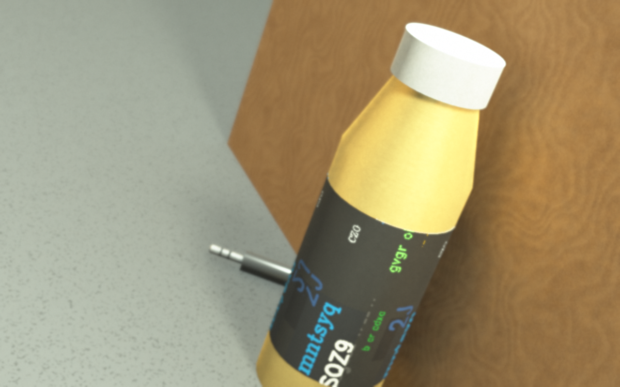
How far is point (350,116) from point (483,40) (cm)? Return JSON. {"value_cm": 8.2}
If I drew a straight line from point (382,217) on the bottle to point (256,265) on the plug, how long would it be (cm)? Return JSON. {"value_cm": 10.5}
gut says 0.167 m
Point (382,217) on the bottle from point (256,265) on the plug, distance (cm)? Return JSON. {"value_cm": 10.5}
